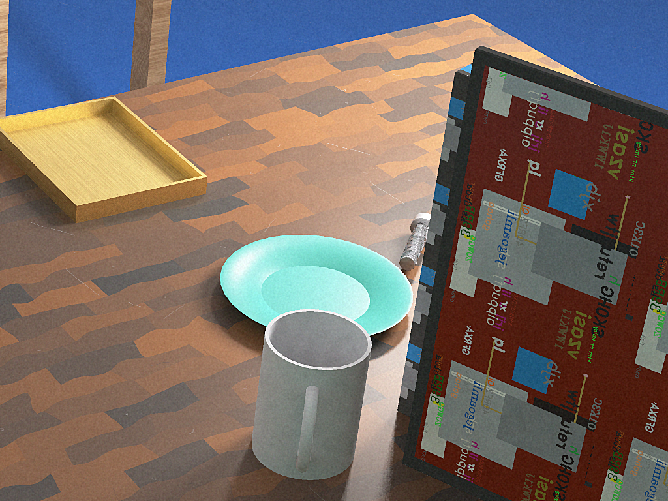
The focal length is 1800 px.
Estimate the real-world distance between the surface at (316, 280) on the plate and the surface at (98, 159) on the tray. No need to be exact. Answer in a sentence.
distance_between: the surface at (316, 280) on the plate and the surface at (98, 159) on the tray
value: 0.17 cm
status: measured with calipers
About 29 cm, going by the photo. Is 0.17 cm a typo?
